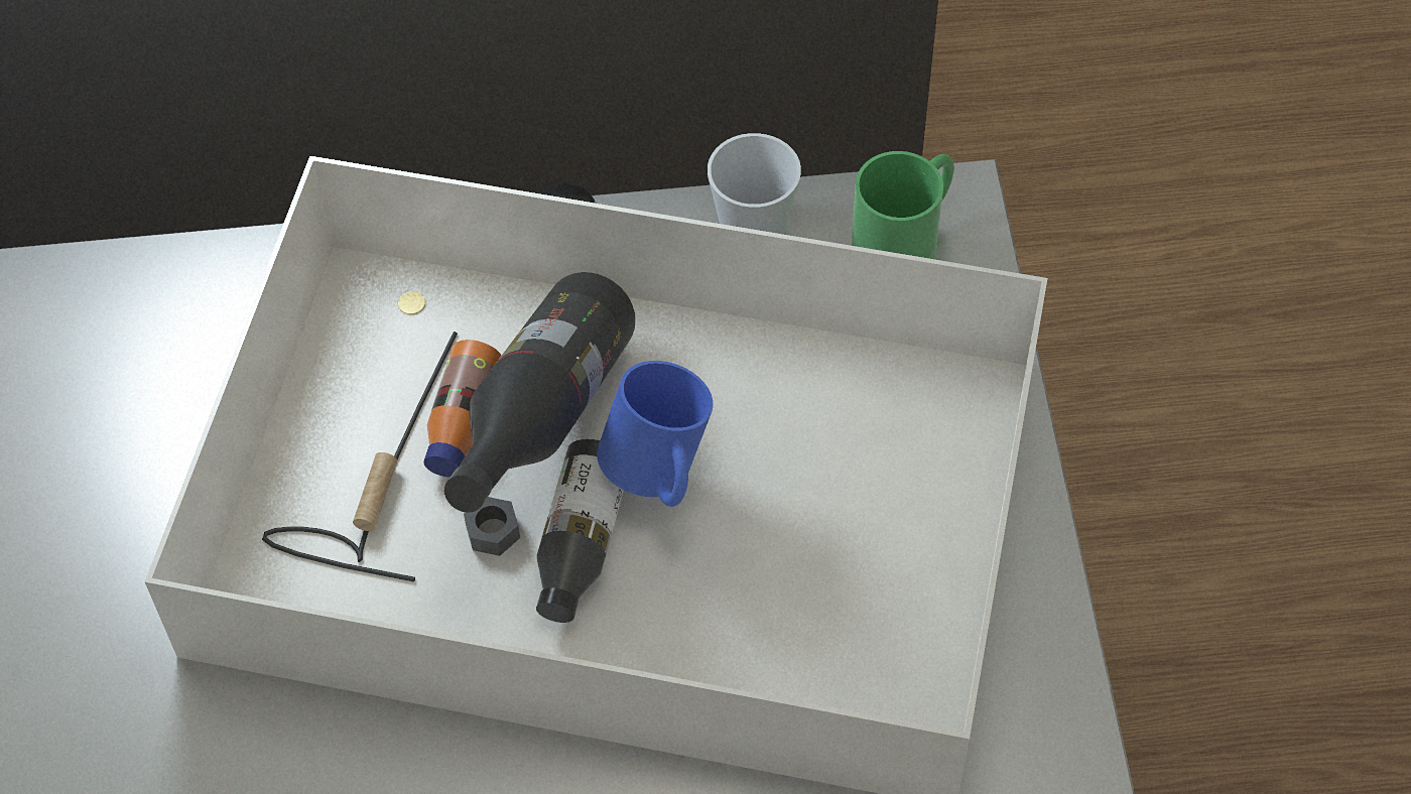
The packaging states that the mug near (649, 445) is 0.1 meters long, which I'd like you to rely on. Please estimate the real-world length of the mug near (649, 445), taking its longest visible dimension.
0.1 meters
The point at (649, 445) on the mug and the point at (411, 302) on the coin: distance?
approx. 0.3 meters
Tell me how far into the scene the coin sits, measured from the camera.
approx. 1.9 meters
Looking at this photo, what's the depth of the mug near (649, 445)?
approx. 1.7 meters
